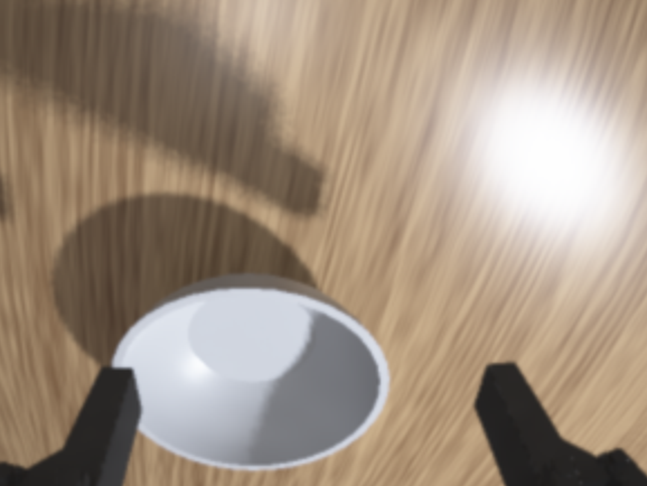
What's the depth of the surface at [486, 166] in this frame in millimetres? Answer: 169 millimeters.
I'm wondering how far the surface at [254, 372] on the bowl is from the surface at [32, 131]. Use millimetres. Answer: 124 millimeters.
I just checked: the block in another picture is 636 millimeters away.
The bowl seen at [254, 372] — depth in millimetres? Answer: 206 millimeters.
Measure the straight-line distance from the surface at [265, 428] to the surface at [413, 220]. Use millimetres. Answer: 103 millimeters.
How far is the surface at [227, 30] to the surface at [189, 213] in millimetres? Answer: 62 millimeters.
